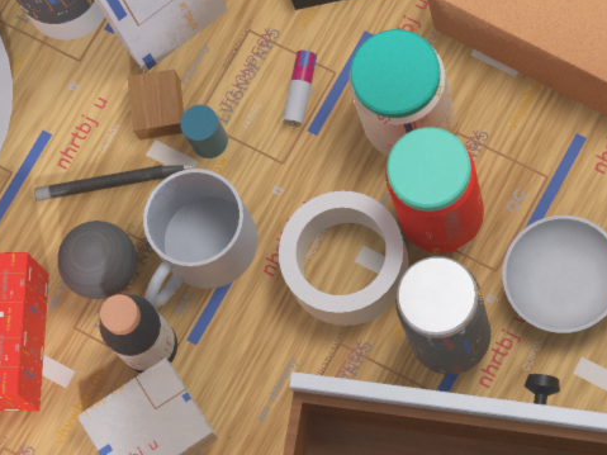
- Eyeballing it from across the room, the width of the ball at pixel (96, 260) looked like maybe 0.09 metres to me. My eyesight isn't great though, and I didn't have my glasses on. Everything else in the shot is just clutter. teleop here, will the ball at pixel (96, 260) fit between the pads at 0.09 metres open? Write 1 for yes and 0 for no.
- 1
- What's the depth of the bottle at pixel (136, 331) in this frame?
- around 1.8 metres
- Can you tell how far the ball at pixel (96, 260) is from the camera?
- around 1.86 metres
